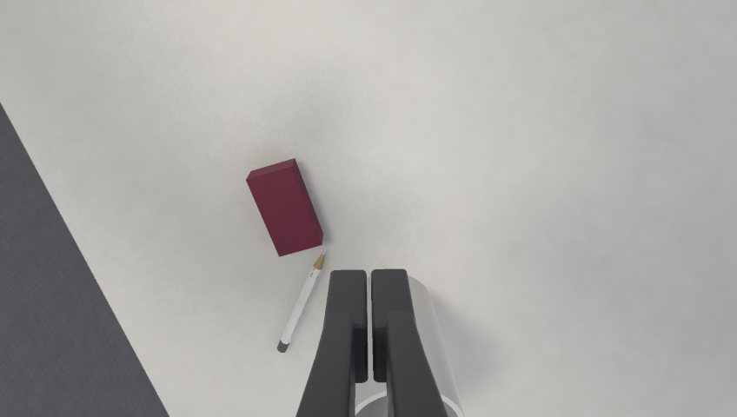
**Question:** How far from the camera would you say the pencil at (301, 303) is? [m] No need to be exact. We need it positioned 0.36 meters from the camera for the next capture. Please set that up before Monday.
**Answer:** 0.33

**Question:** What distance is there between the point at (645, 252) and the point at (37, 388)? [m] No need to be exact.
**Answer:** 0.76

